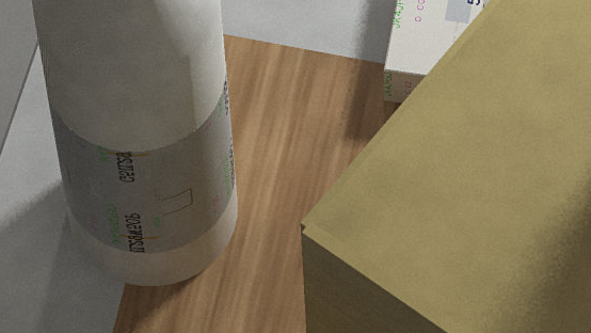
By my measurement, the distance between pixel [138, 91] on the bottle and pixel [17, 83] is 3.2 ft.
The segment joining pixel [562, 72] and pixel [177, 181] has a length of 0.6 ft.
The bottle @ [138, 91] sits 4.8 ft from the camera.
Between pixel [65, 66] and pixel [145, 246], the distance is 0.5 ft.
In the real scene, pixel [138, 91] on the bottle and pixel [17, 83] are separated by 3.2 ft, point to point.
